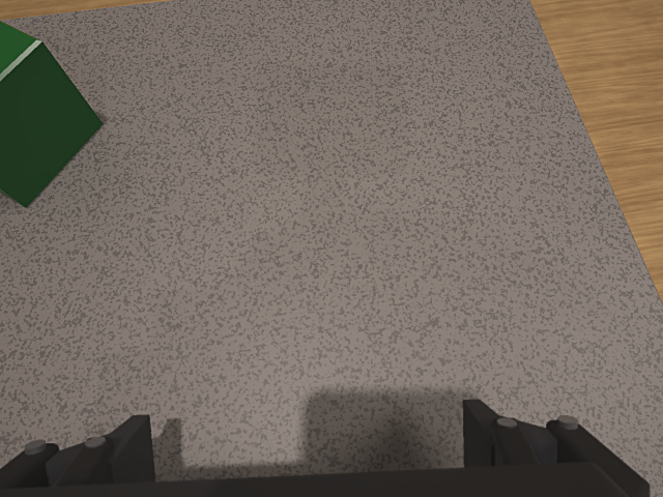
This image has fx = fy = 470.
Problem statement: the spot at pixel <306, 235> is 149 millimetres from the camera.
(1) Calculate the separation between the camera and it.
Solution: 149 millimetres
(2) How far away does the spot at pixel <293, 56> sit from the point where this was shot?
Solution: around 178 millimetres
